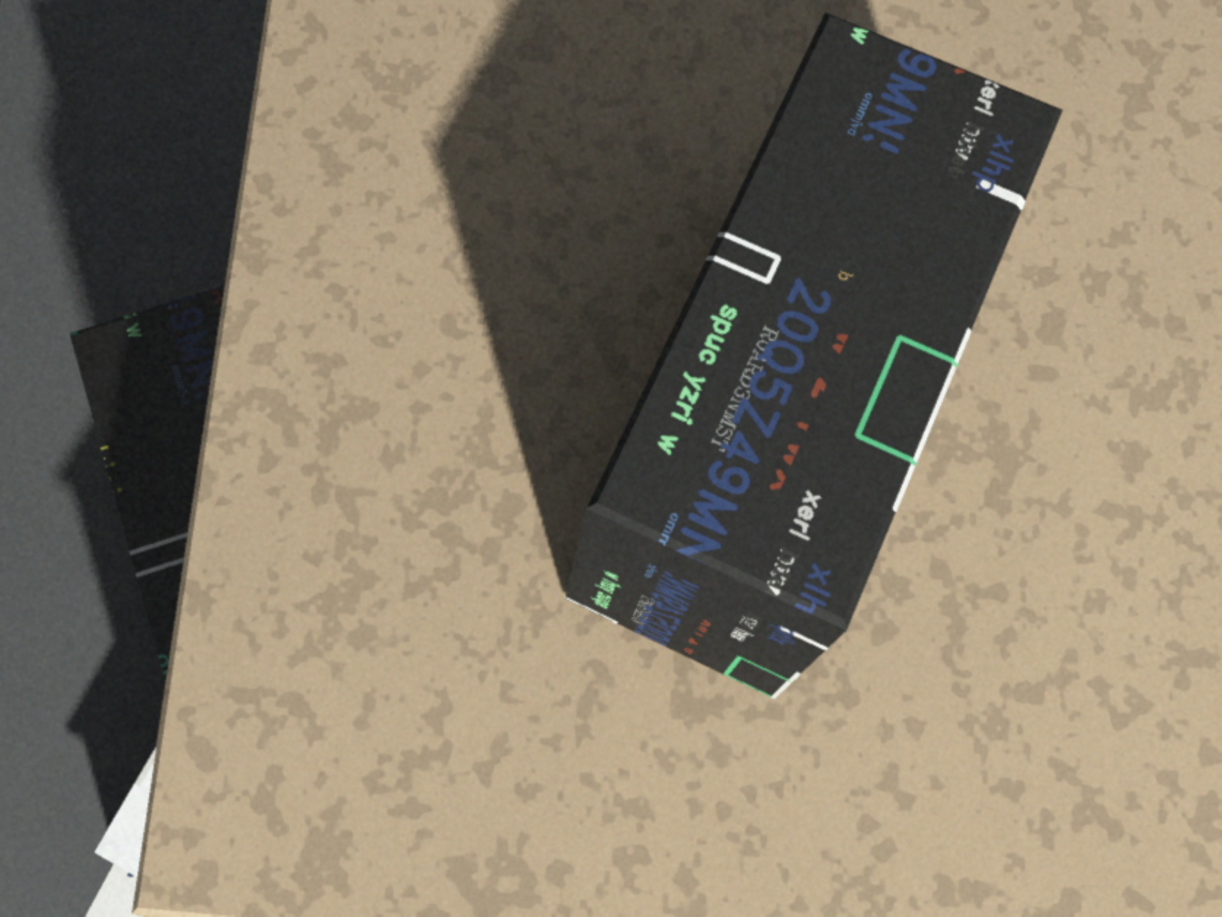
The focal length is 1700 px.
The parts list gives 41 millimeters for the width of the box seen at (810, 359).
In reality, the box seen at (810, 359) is 41 millimeters wide.
